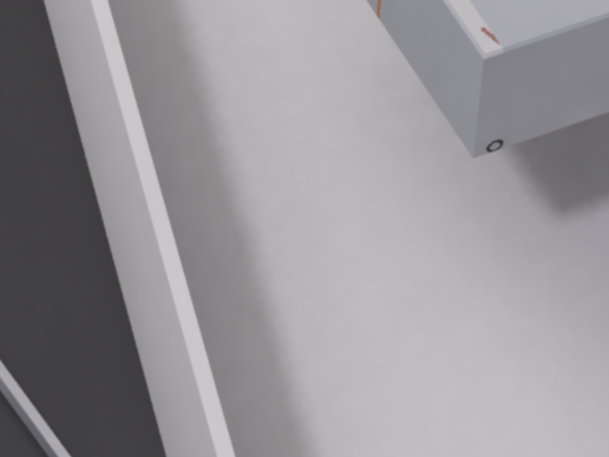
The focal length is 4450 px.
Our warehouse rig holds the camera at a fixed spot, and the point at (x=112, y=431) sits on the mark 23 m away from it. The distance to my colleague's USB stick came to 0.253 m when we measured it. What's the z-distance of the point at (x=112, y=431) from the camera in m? That 23 m doesn't fit this picture. I'd estimate 1.114 m.
